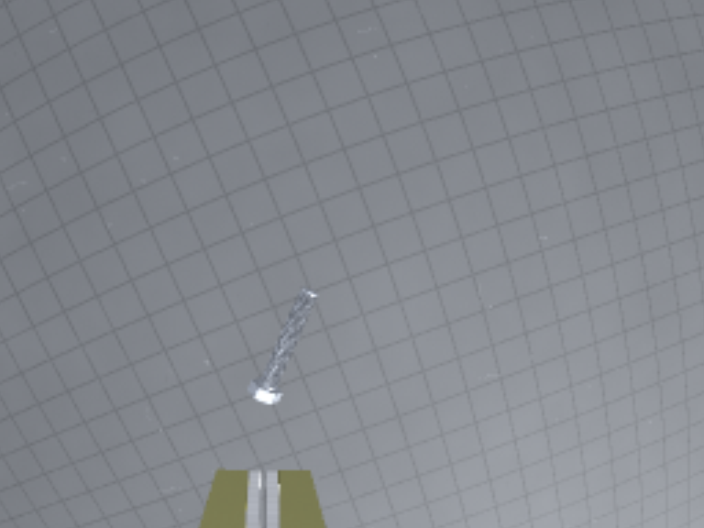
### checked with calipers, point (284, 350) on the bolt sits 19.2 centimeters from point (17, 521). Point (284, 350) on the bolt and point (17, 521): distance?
19.2 centimeters

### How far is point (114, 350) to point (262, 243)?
9.1 centimeters

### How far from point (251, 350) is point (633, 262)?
20.6 centimeters

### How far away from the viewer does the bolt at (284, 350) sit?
28 centimeters

